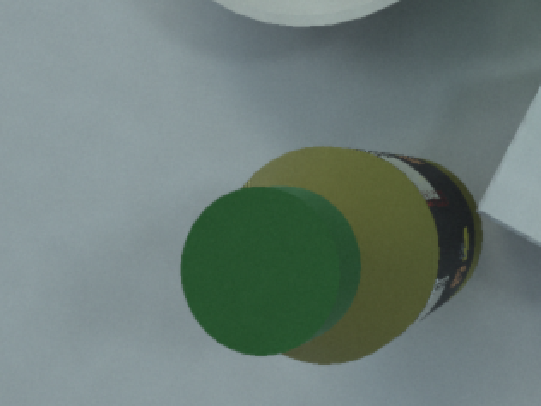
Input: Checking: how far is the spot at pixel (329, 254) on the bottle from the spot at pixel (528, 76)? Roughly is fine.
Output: Roughly 12 cm.
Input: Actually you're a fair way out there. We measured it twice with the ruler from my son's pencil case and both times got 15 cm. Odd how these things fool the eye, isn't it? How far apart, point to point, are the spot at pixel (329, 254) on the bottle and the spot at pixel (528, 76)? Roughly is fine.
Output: 15 cm.
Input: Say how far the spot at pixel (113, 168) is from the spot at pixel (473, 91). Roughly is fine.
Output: Roughly 15 cm.
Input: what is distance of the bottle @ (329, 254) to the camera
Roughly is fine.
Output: Roughly 19 cm.
